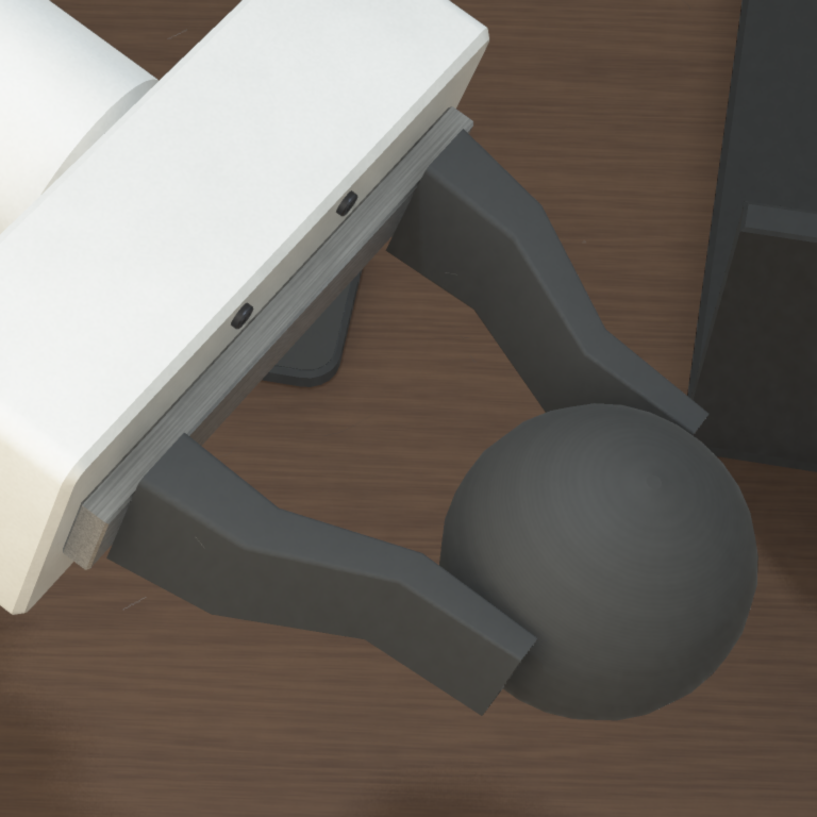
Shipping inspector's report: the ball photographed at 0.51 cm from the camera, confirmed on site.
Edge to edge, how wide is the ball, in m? Looks like 0.049 metres.
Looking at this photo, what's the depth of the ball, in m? About 0.514 metres, going by the photo. Is 0.51 cm a typo?
